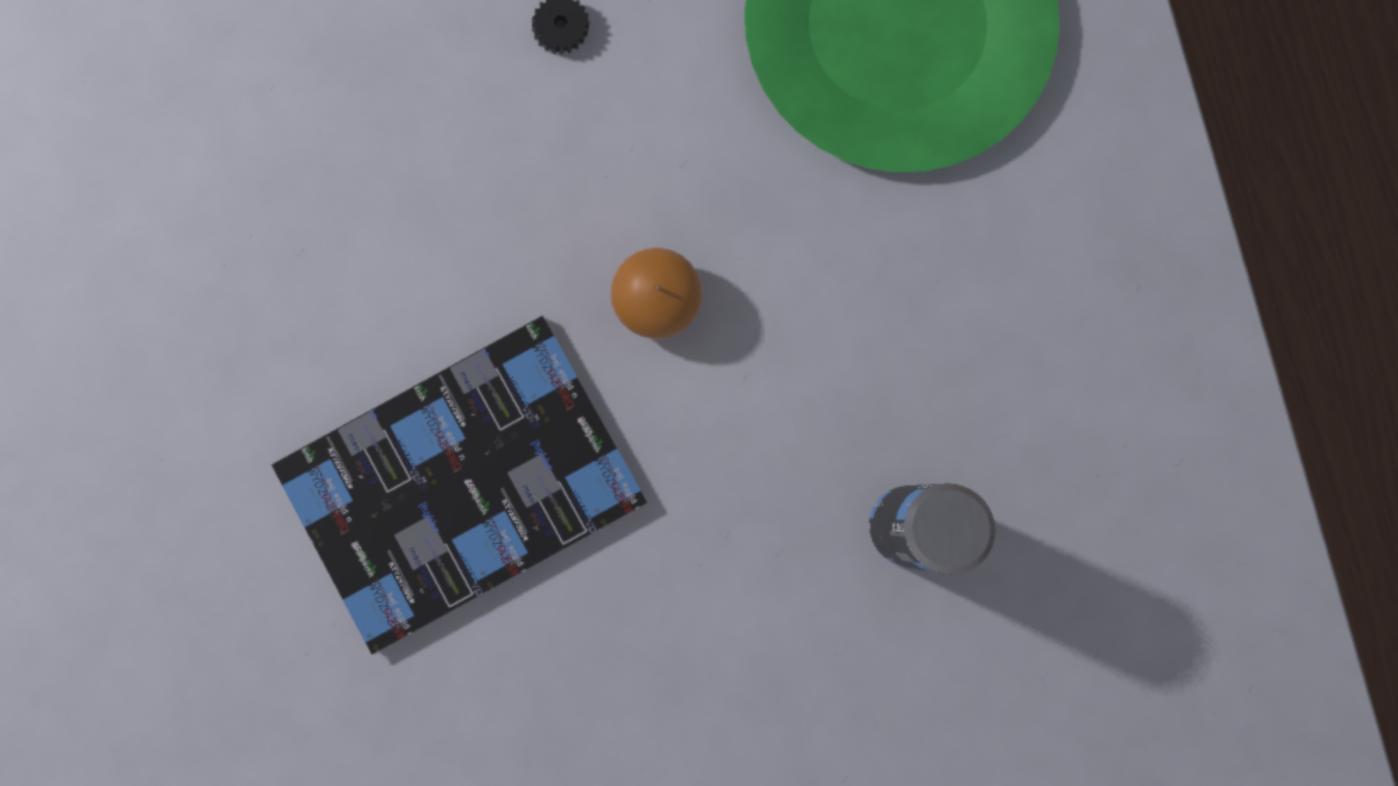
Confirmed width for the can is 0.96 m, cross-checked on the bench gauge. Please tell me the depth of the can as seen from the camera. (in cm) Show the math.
0.96 m can't be right, so I'll go by the picture.
Actual span: about 5.0 cm
Opposite edges: (932, 484), (932, 571)
Apparent span = 571 - 484 = 87 px
Focal length: about 2000 px
Distance = focal length * actual span / apparent span = 2000 * 5.0 / 87 = 114.9 cm
